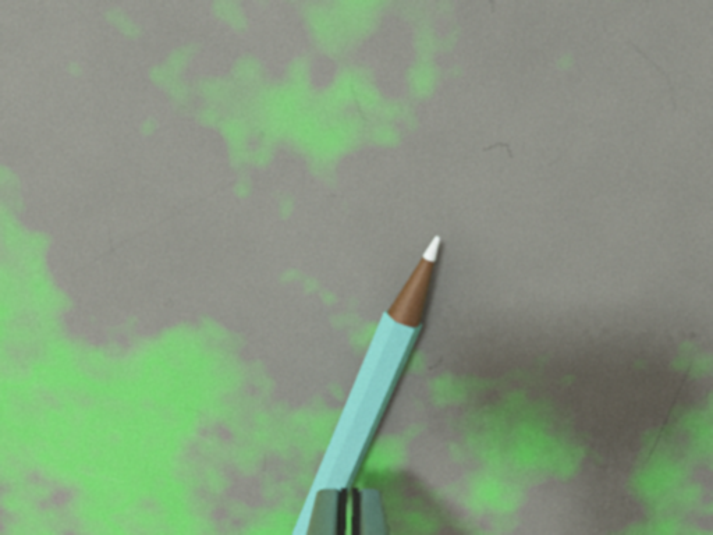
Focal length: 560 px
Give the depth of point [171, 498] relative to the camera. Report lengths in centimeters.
I'd say 14.9 centimeters.
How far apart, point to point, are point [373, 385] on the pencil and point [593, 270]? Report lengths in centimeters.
The distance is about 5.5 centimeters.
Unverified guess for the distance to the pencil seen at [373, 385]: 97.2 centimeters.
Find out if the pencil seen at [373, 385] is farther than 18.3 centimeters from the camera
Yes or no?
No
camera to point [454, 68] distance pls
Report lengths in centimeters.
11.1 centimeters or so.
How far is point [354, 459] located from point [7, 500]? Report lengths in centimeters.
The distance is about 9.7 centimeters.
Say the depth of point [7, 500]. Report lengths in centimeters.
I'd estimate 15.1 centimeters.
